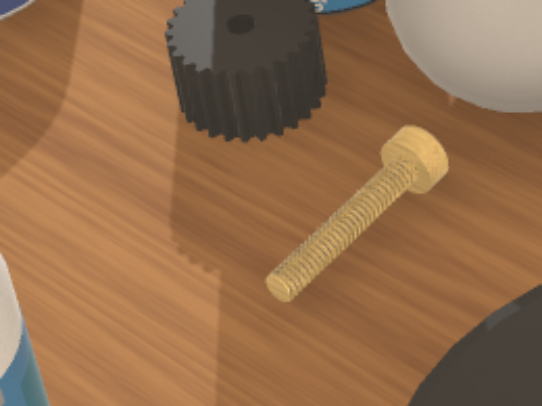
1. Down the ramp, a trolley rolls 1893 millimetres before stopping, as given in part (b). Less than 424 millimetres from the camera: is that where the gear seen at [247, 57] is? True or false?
False.
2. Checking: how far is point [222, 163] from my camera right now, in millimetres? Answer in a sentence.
The distance from the camera to point [222, 163] is 571 millimetres.
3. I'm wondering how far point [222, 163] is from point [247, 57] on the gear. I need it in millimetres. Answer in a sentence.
The Euclidean distance from point [247, 57] on the gear to point [222, 163] measures 28 millimetres.
